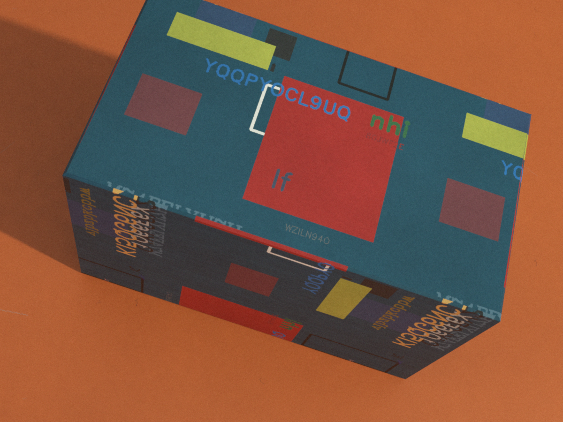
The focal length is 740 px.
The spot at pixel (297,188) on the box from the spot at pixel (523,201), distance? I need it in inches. I get 5 inches.
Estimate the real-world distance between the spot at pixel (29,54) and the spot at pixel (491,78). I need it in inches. It comes to 8 inches.
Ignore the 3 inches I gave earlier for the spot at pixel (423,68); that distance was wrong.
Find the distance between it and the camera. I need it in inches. About 12 inches.
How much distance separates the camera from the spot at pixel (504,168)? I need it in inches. Close to 8 inches.
